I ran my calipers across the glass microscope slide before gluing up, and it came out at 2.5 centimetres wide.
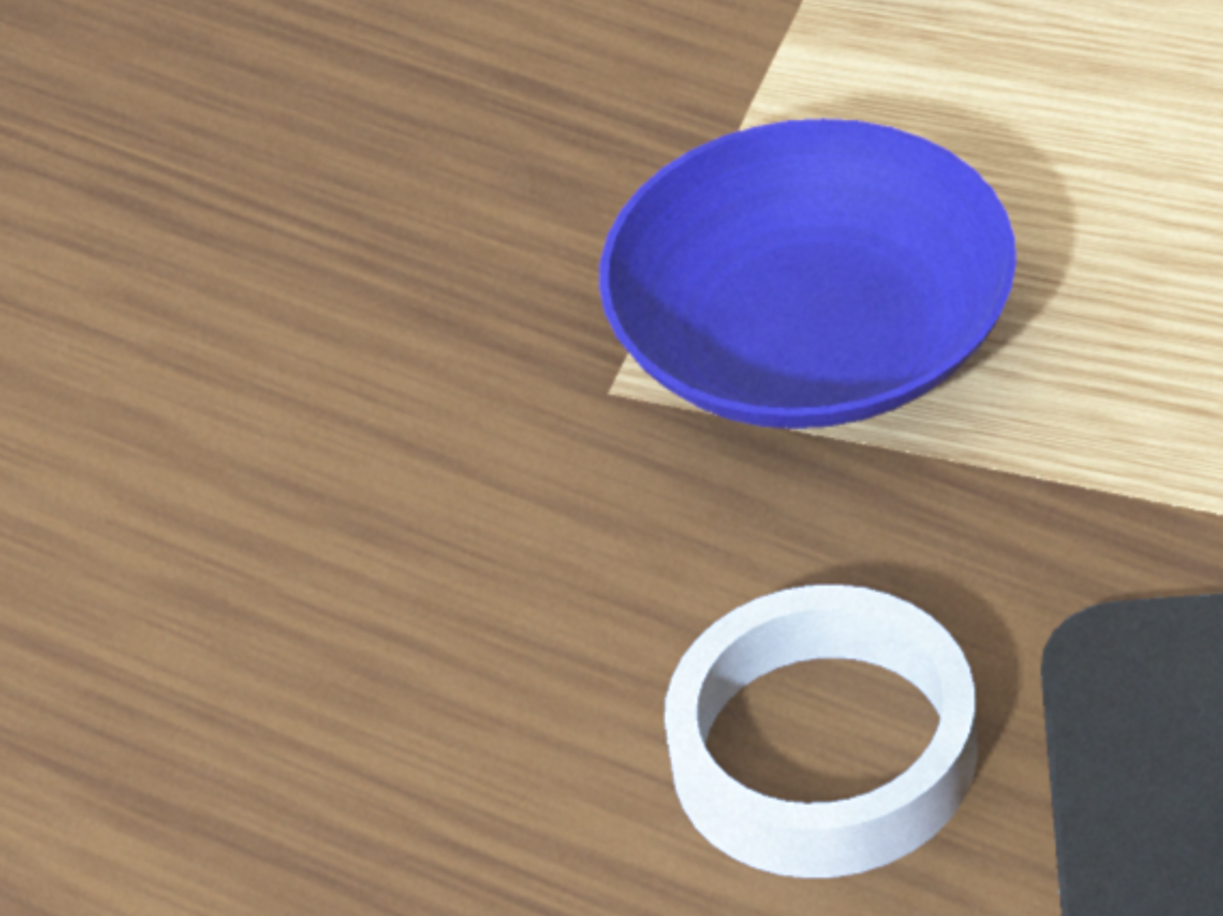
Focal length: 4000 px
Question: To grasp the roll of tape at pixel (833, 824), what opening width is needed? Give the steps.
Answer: Distance ≈ 121.8 cm
Endpoints: (672, 755), (976, 707)
Apparent span = sqrt((976 - 672)^2 + (755 - 707)^2) = 308 px
Physical span = distance * apparent span / focal length = 121.8 * 308 / 4000 = 9.4 cm
